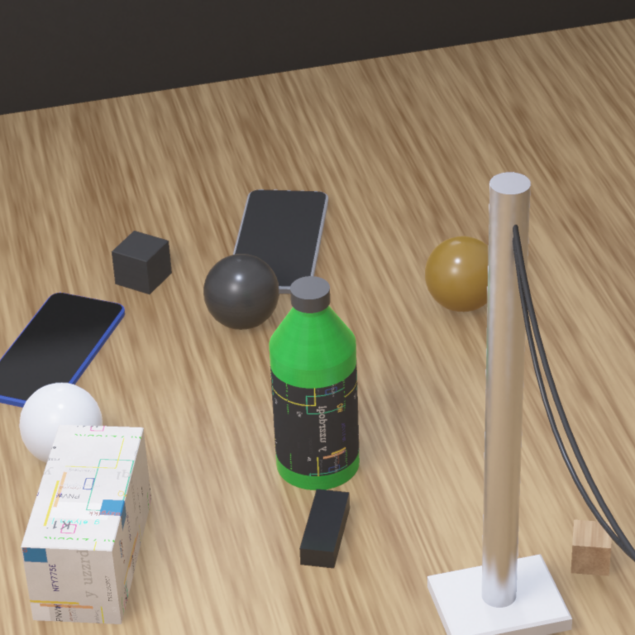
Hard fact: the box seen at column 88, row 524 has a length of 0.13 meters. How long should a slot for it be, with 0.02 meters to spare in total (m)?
0.15 meters.
